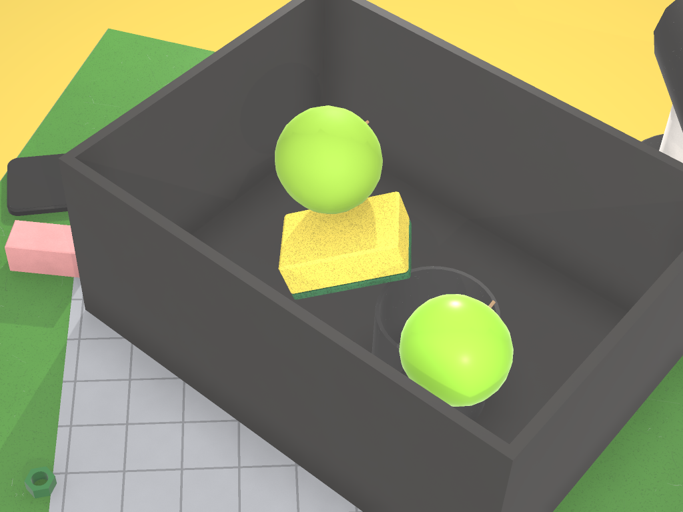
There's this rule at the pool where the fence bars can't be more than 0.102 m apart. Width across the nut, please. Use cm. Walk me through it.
Depth ≈ 93.2 cm
Endpoints: (25, 485), (55, 479)
Apparent span = √((55 − 25)² + (485 − 479)²) = 31 px
Focal length ≈ 1280 px
True span = depth × apparent span / focal length = 93.2 × 31 / 1280 = 2.3 cm
